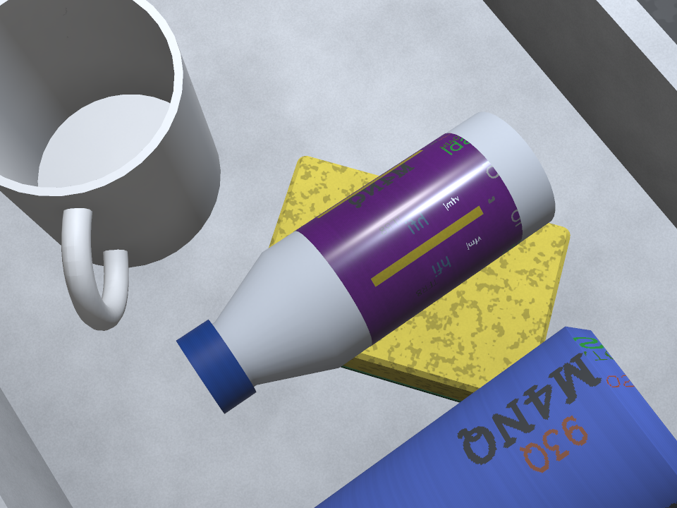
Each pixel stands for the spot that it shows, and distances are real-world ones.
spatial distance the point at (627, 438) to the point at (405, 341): 4 in
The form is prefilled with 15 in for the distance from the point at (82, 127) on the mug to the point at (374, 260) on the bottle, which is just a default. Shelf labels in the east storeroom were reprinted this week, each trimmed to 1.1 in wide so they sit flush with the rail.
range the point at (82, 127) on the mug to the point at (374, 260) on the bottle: 7 in
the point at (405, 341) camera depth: 13 in
